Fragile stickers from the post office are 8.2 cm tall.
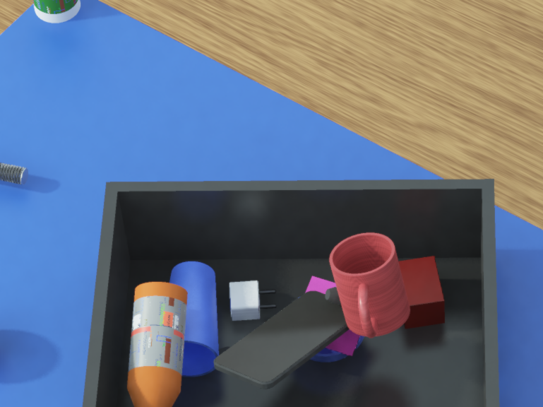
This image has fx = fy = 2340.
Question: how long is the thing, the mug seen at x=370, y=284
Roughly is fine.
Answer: About 10 cm.

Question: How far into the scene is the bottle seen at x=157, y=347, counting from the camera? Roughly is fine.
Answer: About 229 cm.

